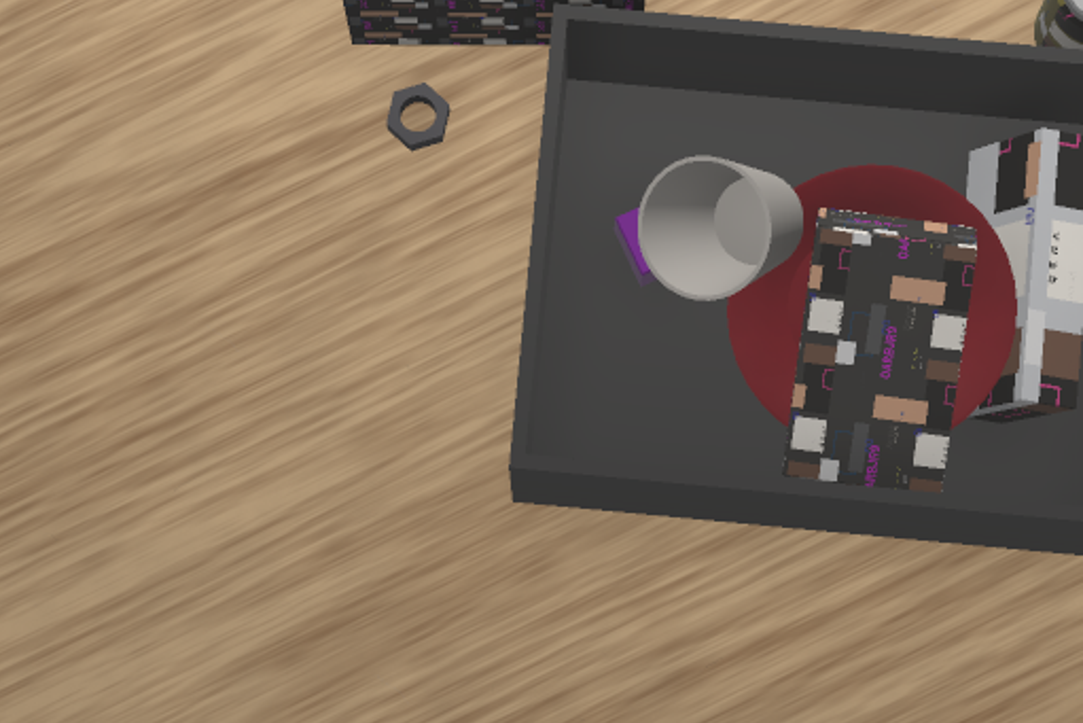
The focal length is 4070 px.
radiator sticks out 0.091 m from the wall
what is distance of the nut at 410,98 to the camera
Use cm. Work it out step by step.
Physical size: about 3.7 cm
Edges: (391, 110), (445, 123)
Size in the image = sqrt((445 - 391)^2 + (123 - 110)^2) = 56 px
Depth = focal length * physical size / size in the image = 4070 * 3.7 / 56 = 268.9 cm
